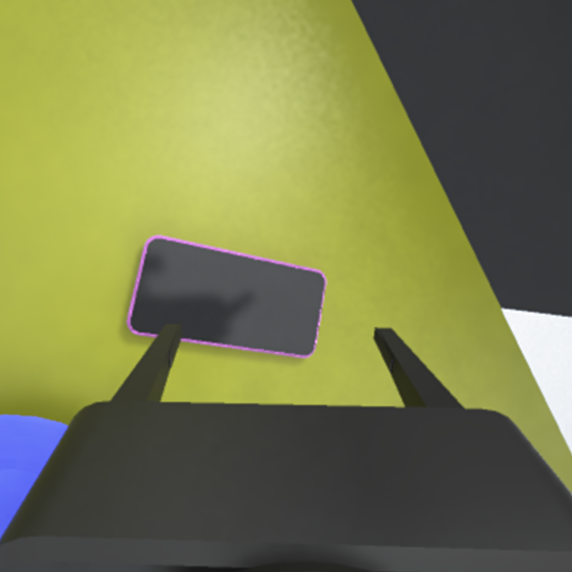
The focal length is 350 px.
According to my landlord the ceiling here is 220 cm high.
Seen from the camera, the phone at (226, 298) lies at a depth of 26 cm.
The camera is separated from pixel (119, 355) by 24 cm.
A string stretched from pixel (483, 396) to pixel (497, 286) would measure 45 cm.
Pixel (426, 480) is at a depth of 9 cm.
